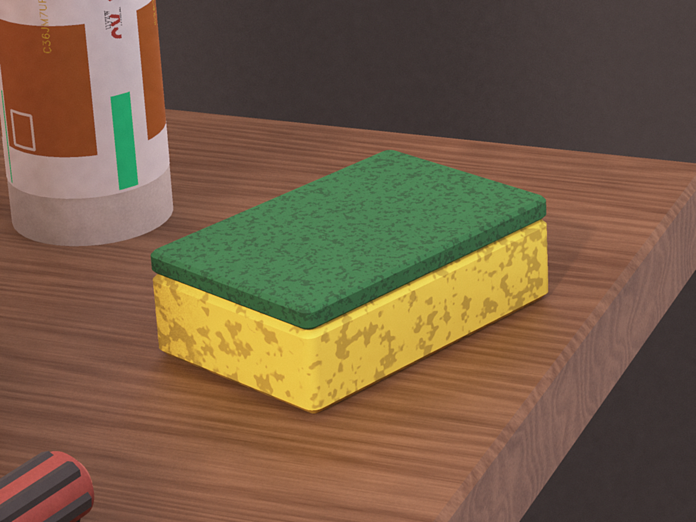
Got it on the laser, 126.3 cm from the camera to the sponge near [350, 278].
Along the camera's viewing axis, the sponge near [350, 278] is 126.3 cm out.
